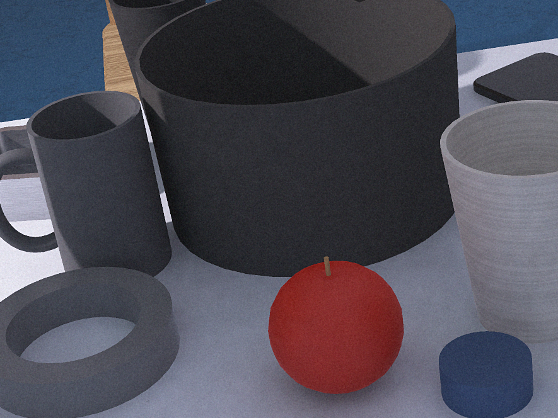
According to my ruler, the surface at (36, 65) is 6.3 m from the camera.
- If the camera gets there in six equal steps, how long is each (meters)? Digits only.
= 1.05
